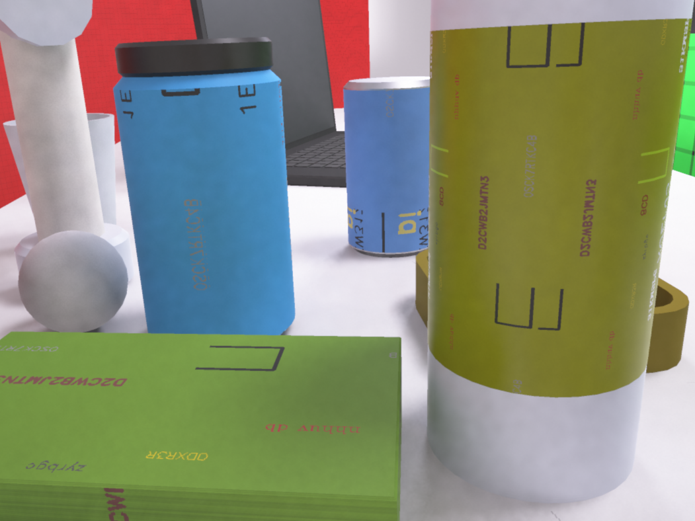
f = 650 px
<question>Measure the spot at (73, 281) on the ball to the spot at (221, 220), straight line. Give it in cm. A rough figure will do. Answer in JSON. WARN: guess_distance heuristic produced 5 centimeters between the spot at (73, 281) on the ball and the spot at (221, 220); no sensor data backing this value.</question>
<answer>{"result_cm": 9}</answer>
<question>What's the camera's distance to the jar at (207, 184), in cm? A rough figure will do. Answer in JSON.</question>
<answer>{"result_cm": 29}</answer>
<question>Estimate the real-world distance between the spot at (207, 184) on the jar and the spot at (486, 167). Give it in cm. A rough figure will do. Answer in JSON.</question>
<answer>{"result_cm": 15}</answer>
